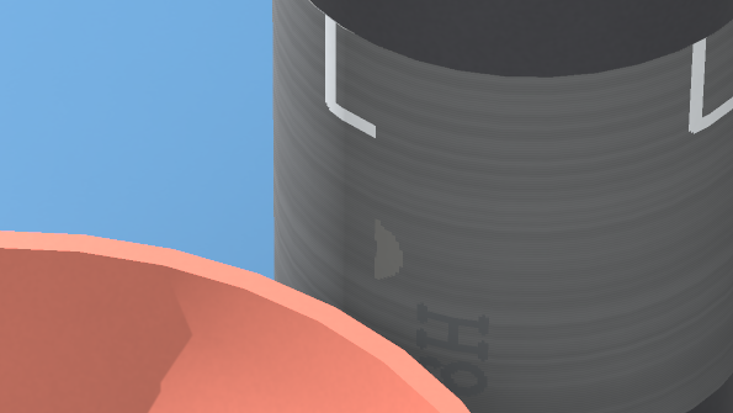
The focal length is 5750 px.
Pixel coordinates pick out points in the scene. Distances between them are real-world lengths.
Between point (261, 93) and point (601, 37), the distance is 4.6 inches.
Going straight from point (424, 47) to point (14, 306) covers 2.6 inches.
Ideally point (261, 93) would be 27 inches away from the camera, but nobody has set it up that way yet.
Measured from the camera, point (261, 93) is 27.9 inches away.
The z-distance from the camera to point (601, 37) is 23.6 inches.
